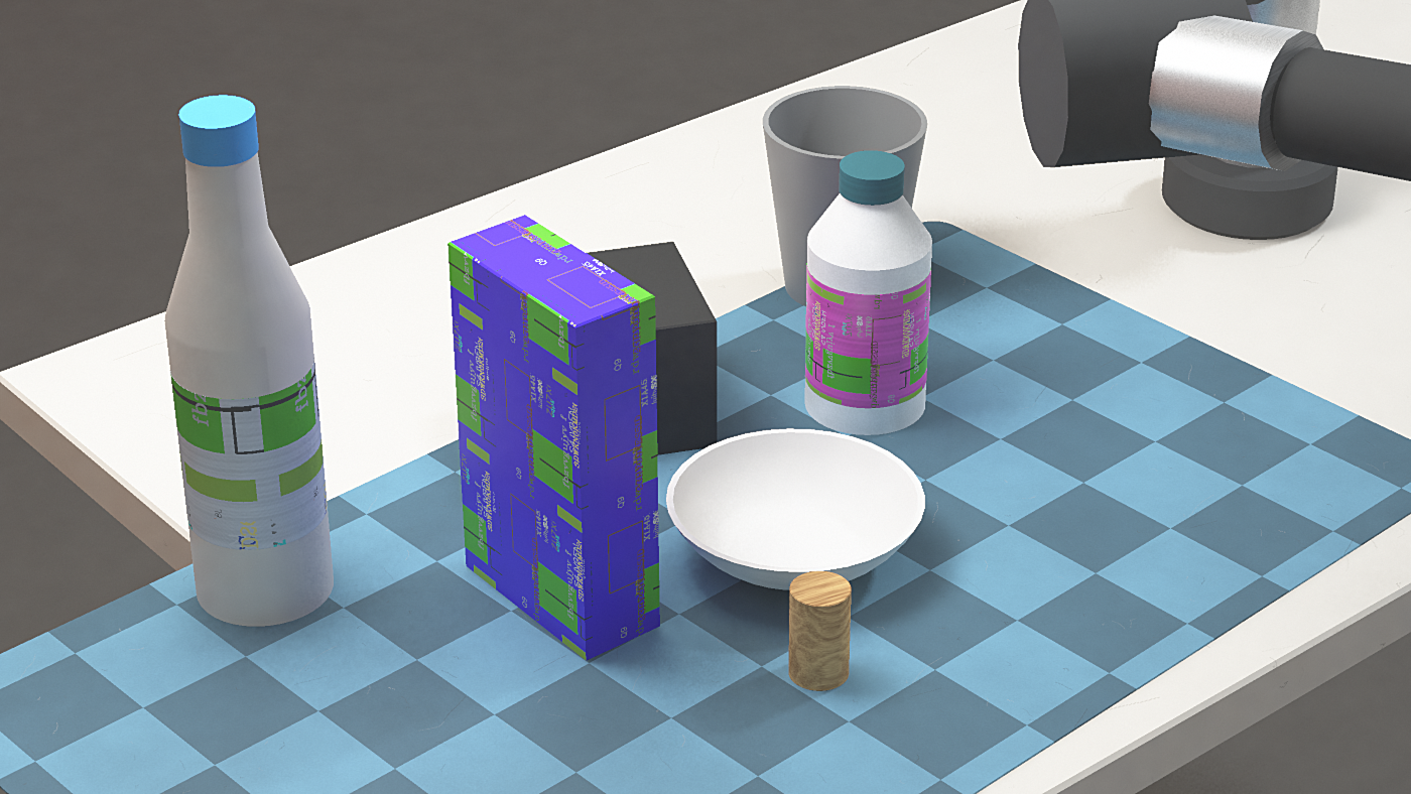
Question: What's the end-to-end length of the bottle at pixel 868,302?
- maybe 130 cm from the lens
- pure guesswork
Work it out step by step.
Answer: Distance from the camera ≈ 136.4 cm
Opposite edges: (863, 434), (872, 150)
Apparent span = sqrt((872 - 863)^2 + (434 - 150)^2) = 284 px
Focal length ≈ 2910 px
Real span = distance from the camera * apparent span / focal length = 136.4 * 284 / 2910 = 13.3 cm
